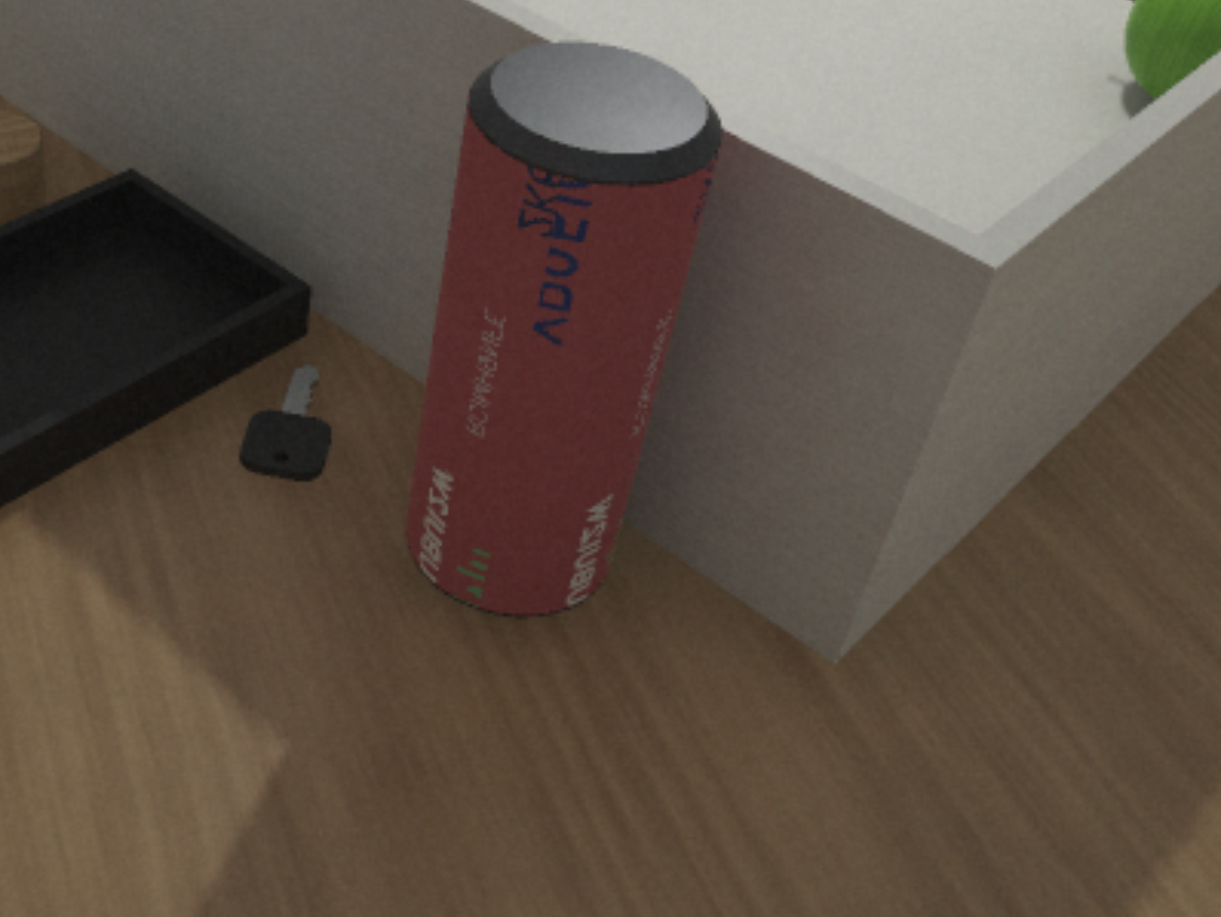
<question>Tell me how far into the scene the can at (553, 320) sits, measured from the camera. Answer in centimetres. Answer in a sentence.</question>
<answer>The depth is 34 centimetres.</answer>
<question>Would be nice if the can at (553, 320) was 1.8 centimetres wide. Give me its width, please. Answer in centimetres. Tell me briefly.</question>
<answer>Probably around 5.1 centimetres.</answer>
